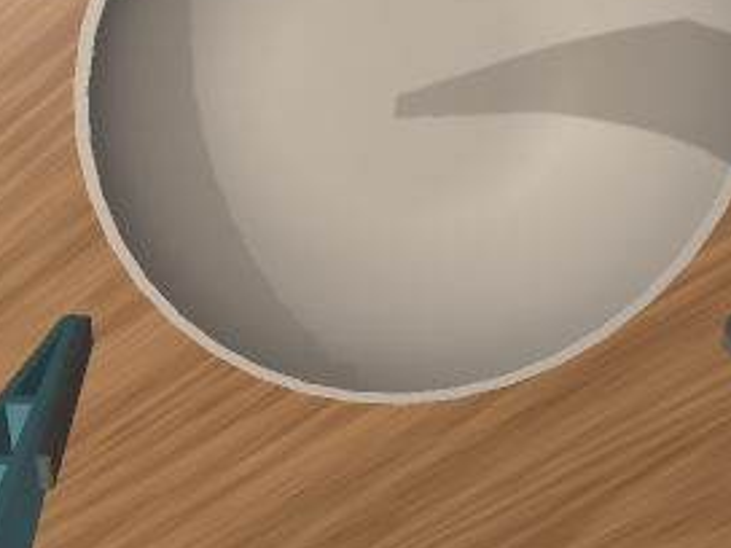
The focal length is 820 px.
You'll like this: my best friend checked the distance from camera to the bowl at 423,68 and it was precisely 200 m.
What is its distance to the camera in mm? About 200 mm, going by the photo. Is 200 m a typo?
